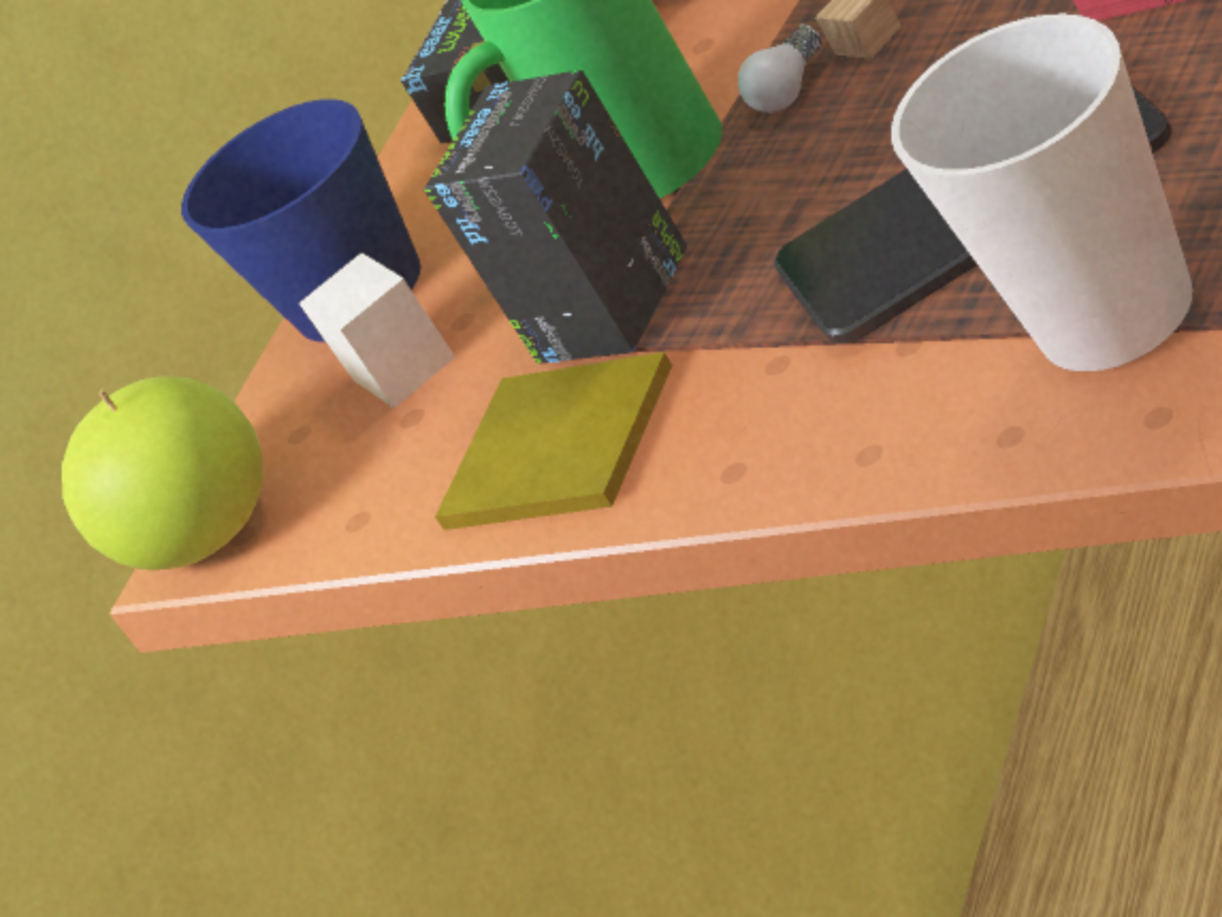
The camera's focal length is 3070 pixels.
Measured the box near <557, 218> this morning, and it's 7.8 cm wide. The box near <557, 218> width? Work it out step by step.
True span = 7.8 cm, as given
Answer: 7.8 cm
